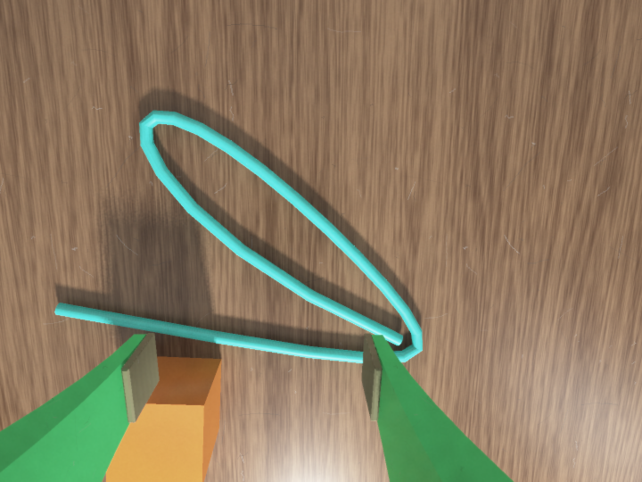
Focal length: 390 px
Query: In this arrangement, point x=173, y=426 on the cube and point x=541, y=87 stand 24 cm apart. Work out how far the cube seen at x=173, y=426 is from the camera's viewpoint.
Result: around 17.5 cm
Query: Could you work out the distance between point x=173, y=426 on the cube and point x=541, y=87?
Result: 24 cm
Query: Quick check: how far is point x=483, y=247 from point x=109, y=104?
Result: around 20.3 cm
